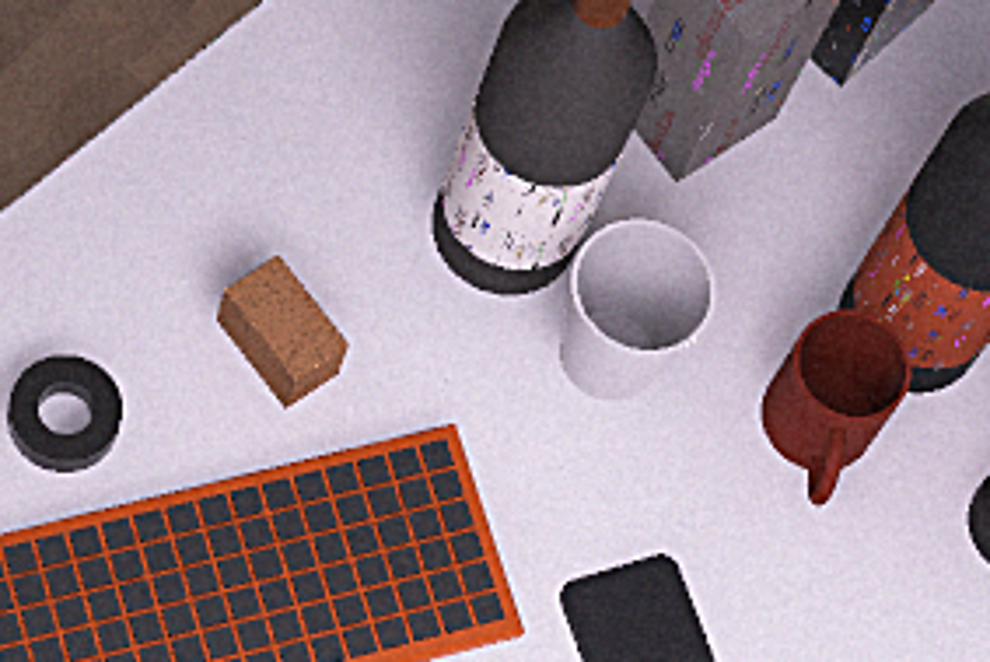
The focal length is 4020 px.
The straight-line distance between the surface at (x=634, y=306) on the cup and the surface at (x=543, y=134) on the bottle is 0.22 meters.
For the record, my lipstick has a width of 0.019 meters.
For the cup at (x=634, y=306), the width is 0.11 meters.
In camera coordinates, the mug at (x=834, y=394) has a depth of 2.36 meters.
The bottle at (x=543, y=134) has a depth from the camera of 2.17 meters.
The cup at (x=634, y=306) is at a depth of 2.35 meters.
